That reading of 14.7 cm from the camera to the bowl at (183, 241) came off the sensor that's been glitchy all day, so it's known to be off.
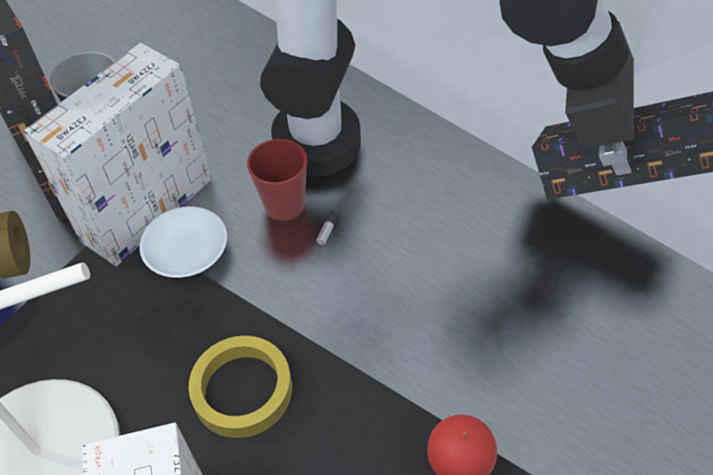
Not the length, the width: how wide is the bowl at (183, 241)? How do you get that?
Depth: about 94.9 cm
Endpoints: (144, 261), (222, 222)
Apparent size = sqrt((222 - 144)^2 + (261 - 222)^2) = 87 px
Focal length: about 840 px
Actual size = depth * apparent size / focal length = 94.9 * 87 / 840 = 9.8 cm
